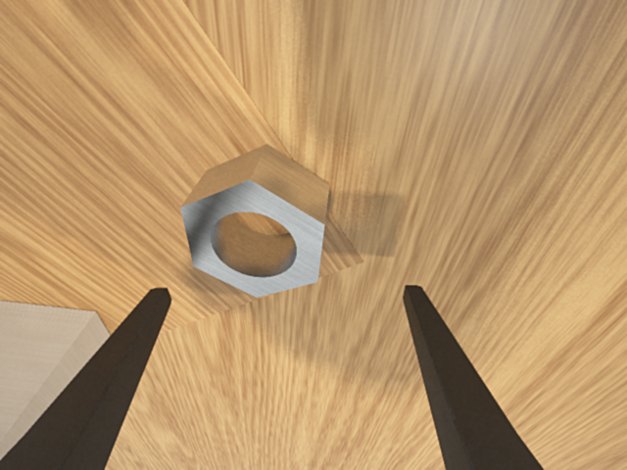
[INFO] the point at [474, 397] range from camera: 71 millimetres
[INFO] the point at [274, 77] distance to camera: 86 millimetres
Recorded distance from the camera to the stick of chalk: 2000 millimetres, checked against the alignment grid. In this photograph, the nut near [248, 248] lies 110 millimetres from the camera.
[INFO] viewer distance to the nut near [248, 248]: 110 millimetres
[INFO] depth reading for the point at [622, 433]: 184 millimetres
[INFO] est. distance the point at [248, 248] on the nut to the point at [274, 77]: 52 millimetres
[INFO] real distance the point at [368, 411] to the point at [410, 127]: 172 millimetres
